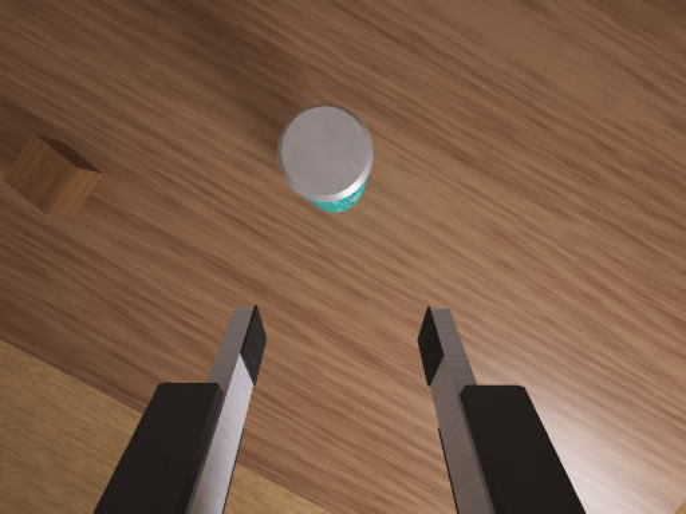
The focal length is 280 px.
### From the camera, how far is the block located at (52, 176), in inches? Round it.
approximately 11 inches

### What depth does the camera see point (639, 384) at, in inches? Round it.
approximately 13 inches

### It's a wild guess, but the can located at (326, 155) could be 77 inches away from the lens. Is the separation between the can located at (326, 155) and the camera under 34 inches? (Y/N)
Y

